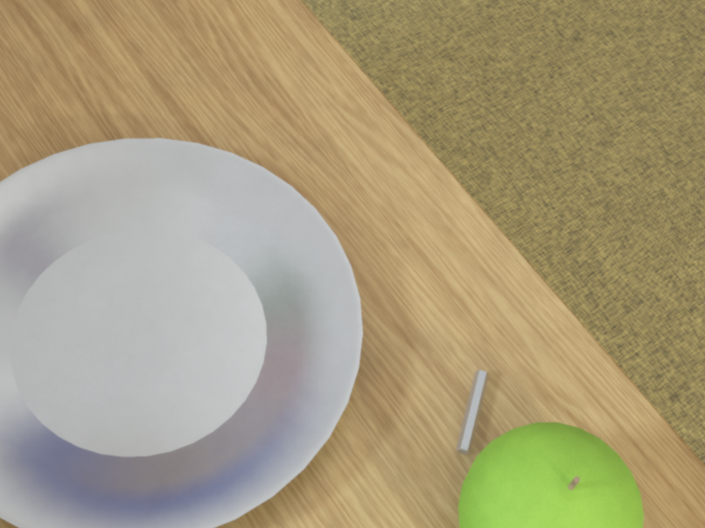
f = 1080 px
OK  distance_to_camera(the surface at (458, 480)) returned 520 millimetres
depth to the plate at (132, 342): 538 millimetres.
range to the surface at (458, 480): 520 millimetres.
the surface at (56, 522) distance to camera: 476 millimetres.
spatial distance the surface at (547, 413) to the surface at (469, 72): 991 millimetres.
